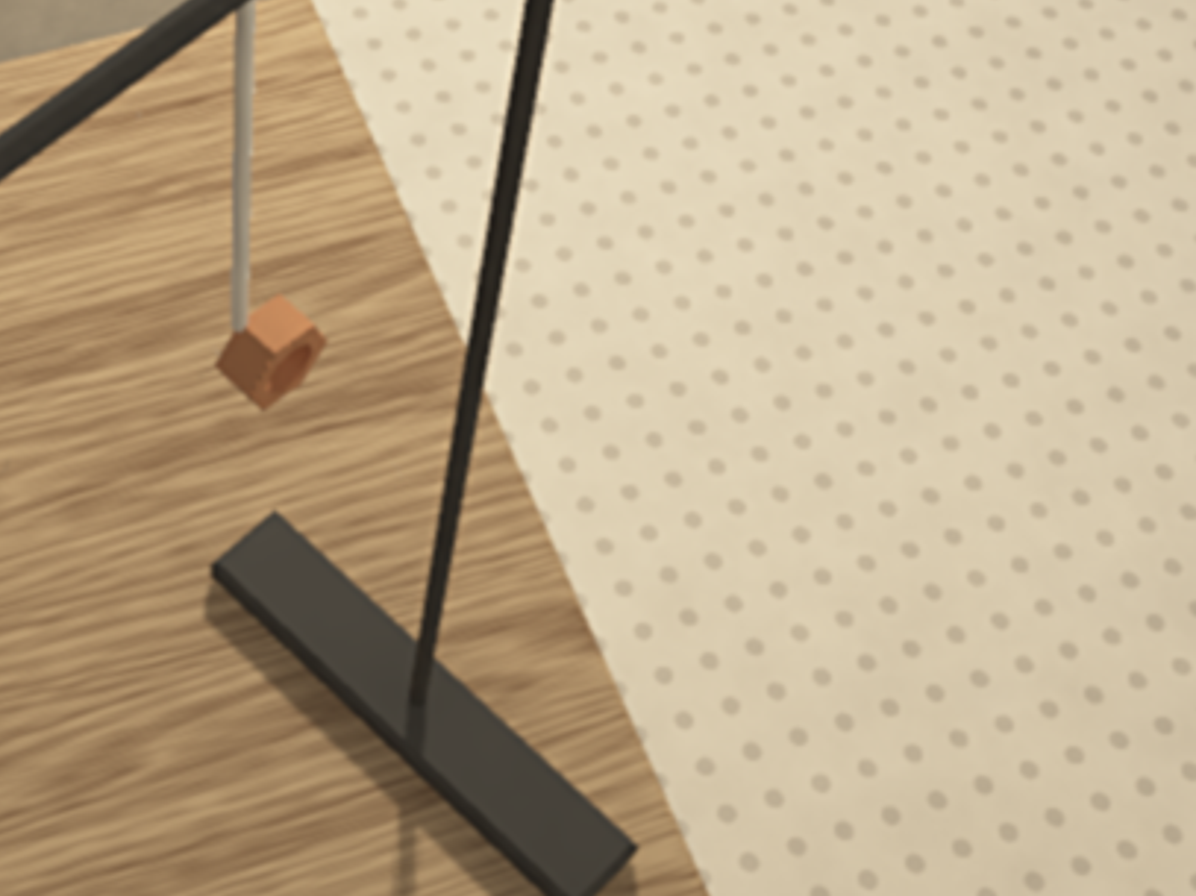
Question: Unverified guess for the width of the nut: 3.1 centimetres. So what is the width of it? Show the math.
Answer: Depth ≈ 45.9 cm
Edges: (237, 387), (305, 318)
Apparent size = √((305 − 237)² + (387 − 318)²) = 97 px
Focal length ≈ 2350 px
Actual size = depth × apparent size ÷ focal length = 45.9 × 97 ÷ 2350 = 1.9 cm
